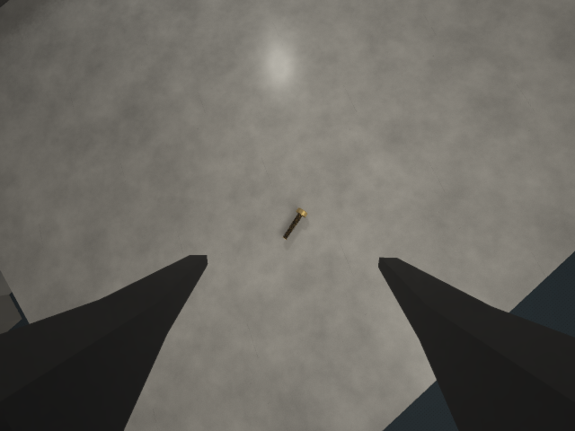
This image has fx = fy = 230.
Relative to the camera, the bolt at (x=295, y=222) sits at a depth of 301 mm.
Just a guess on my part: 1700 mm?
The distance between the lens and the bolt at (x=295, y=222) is 301 mm.
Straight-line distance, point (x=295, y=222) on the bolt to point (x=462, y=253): 212 mm.
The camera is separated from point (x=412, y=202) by 300 mm.
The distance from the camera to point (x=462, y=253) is 284 mm.
